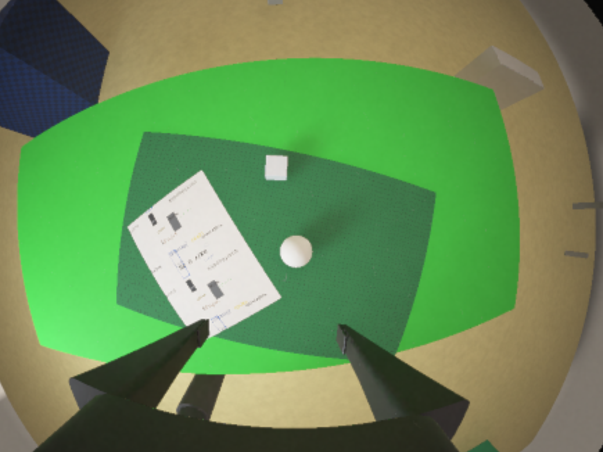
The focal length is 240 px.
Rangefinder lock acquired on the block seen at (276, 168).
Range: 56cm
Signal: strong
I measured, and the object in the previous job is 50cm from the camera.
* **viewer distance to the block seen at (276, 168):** 56cm
